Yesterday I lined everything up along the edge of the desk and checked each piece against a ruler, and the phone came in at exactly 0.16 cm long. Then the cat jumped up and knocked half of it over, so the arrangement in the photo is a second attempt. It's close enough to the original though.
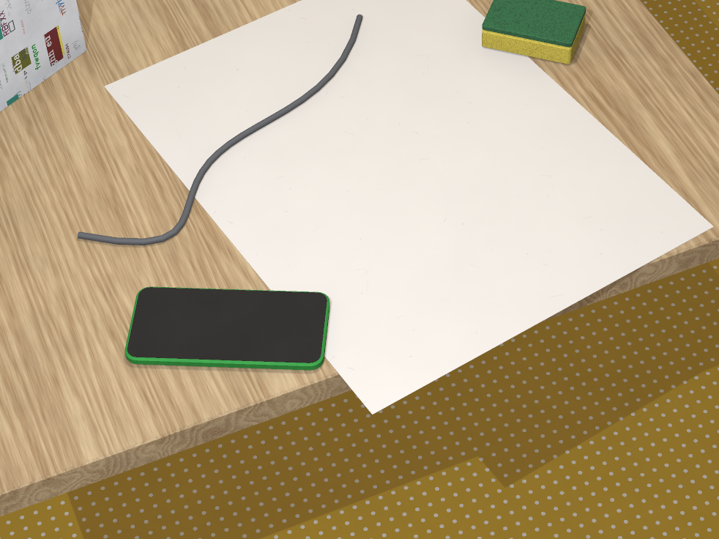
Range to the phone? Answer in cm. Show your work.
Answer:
0.16 cm can't be right, so I'll go by the picture.
True size ≈ 15.8 cm
Edge pixels: (130, 324), (326, 331)
Size in pixels = √((326 - 130)² + (331 - 324)²) = 196 px
Focal length ≈ 1670 px
Distance from the camera = focal length · true size / size in pixels = 1670 · 15.8 / 196 = 134.6 cm
